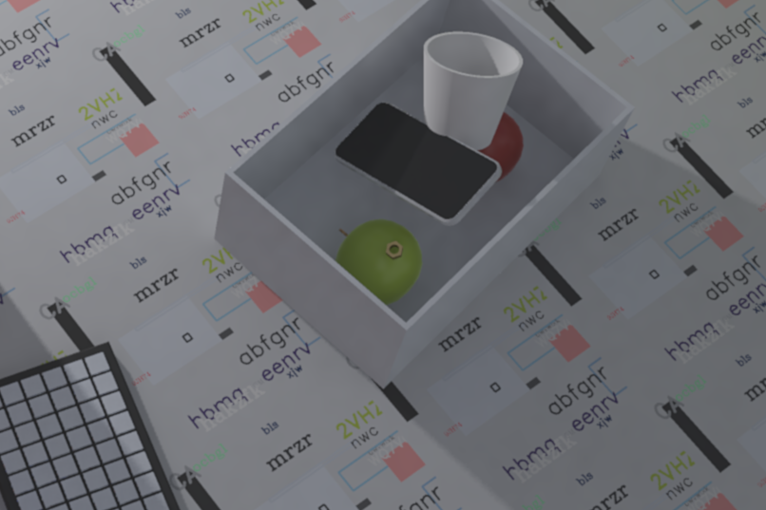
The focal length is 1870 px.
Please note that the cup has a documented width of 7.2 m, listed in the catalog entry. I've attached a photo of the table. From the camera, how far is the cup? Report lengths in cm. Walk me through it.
7.2 m can't be right, so I'll go by the picture.
Physical size ≈ 7.5 cm
Opposite edges: (423, 69), (506, 102)
Size in the image = √((506 − 423)² + (102 − 69)²) = 89 px
Depth = focal length × physical size ÷ size in the image = 1870 × 7.5 ÷ 89 = 157.6 cm
